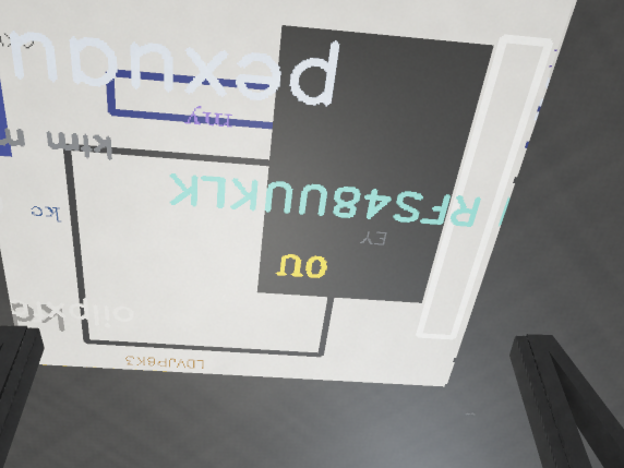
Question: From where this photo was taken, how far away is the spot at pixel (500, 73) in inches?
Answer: Estimated at 6 in.

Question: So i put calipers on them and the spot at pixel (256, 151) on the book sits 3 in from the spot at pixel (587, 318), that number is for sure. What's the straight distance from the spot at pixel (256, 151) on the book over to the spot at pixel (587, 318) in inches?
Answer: No need to estimate: it's 3 in.

